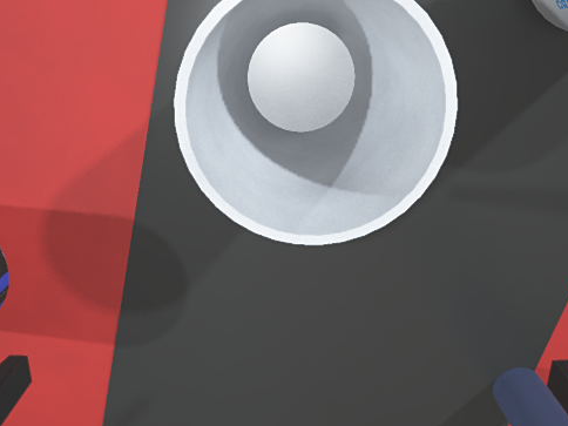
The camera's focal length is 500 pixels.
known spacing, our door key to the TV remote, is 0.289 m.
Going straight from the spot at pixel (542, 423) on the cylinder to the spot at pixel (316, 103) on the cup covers 0.193 m.
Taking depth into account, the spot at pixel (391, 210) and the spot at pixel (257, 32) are 0.091 m apart.
